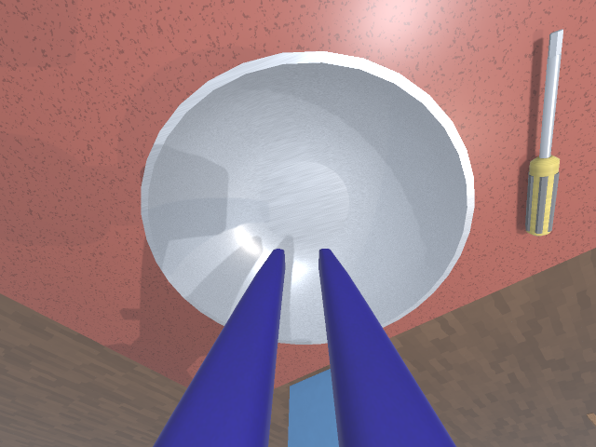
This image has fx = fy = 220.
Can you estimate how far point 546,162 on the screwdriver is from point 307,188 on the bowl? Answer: 13.9 centimeters
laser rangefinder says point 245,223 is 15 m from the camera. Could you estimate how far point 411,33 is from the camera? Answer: 10.9 centimeters
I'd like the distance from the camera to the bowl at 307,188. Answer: 14.4 centimeters
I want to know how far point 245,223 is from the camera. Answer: 15 m can't be right. It looks like about 15.4 centimeters.
